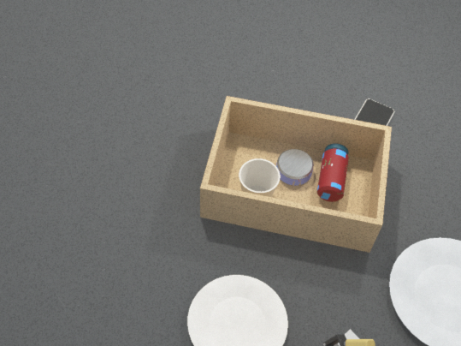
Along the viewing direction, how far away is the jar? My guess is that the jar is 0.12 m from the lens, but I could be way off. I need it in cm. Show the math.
Actual size: about 13.8 cm
Edge pixels: (329, 200), (337, 143)
Apparent size = sqrt((337 - 329)^2 + (200 - 143)^2) = 58 px
Focal length: about 660 px
Depth = focal length * actual size / apparent size = 660 * 13.8 / 58 = 157.0 cm
